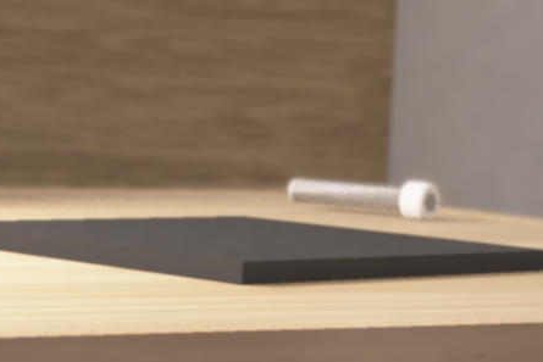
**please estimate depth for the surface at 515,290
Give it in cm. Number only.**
41.1

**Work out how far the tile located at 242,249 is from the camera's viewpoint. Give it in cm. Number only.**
42.2

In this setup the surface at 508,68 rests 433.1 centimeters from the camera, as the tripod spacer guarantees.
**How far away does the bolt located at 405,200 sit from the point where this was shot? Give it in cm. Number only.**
58.5

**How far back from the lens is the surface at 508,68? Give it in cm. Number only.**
433.1

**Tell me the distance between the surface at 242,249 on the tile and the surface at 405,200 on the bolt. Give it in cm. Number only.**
16.8

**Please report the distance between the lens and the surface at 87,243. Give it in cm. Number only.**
42.3

